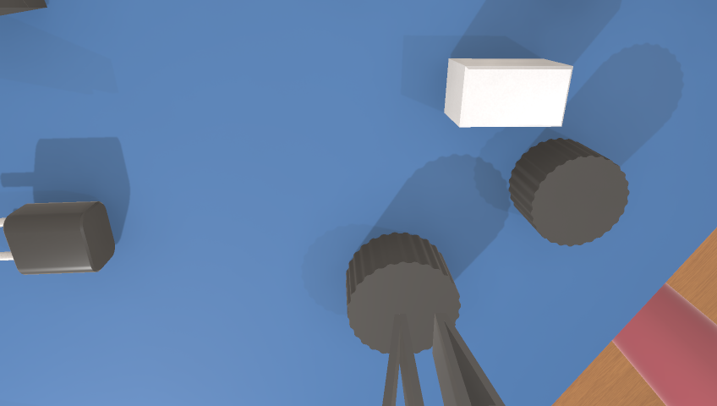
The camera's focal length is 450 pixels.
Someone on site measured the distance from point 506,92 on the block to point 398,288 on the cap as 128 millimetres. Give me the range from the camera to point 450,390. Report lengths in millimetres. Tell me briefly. The camera is separated from point 450,390 by 109 millimetres.
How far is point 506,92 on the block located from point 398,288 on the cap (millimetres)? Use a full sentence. Measured in 3D, the distance from point 506,92 on the block to point 398,288 on the cap is 128 millimetres.
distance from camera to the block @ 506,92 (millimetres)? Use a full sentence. The z-distance from the camera to the block @ 506,92 is 230 millimetres.
